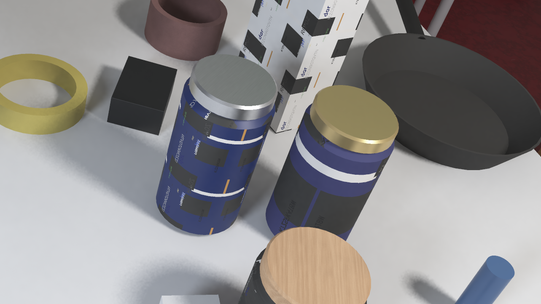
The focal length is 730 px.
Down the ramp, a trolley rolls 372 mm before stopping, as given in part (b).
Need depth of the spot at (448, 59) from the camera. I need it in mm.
992 mm, roughly.

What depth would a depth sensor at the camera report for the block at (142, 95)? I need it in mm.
Looks like 740 mm.

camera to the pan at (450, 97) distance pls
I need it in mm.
Approximately 962 mm.

